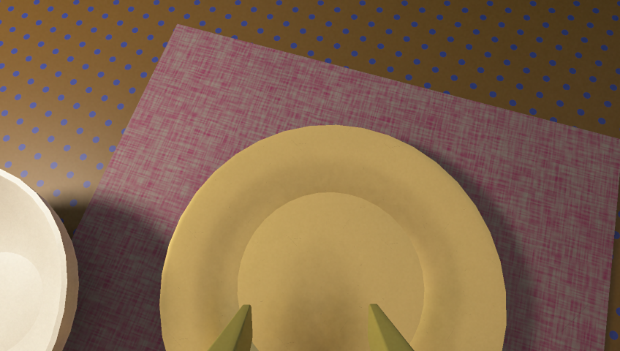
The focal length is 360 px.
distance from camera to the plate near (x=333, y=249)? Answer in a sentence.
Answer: The range from the camera to the plate near (x=333, y=249) is 9.2 inches.
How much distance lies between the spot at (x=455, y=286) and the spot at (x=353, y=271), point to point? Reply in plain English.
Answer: Straight-line distance, the spot at (x=455, y=286) to the spot at (x=353, y=271): 2.4 inches.
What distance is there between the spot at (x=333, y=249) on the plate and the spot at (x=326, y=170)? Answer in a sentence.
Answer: A string stretched from the spot at (x=333, y=249) on the plate to the spot at (x=326, y=170) would measure 2 inches.
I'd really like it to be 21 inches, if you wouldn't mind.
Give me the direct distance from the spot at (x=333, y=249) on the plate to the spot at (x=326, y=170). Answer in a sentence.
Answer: The distance from the spot at (x=333, y=249) on the plate to the spot at (x=326, y=170) is 2 inches.
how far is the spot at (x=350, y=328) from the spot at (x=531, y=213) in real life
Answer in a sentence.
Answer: The Euclidean distance from the spot at (x=531, y=213) to the spot at (x=350, y=328) measures 5.6 inches.
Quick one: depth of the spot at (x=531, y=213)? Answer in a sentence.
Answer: The distance between the lens and the spot at (x=531, y=213) is 9.5 inches.
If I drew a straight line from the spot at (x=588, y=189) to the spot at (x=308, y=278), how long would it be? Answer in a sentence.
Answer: As the crow flies, the spot at (x=588, y=189) to the spot at (x=308, y=278) is 7.8 inches.
